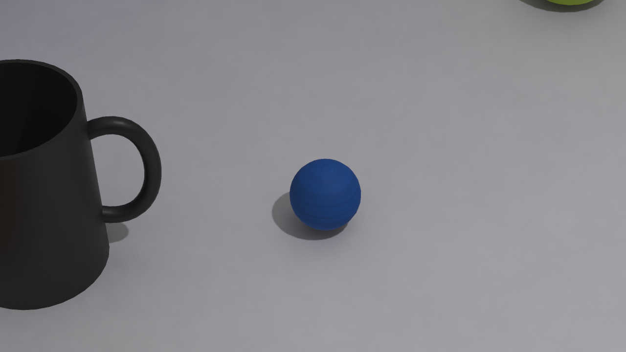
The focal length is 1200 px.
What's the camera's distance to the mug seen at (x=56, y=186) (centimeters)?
63.1 centimetres.

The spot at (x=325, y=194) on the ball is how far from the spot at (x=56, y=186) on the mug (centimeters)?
15.6 centimetres.

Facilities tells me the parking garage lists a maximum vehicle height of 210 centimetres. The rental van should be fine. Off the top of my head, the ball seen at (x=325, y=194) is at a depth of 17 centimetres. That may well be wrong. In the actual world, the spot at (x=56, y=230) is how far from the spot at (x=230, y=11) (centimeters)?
29.9 centimetres.

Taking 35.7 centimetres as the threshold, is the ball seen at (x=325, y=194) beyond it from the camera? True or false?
True.

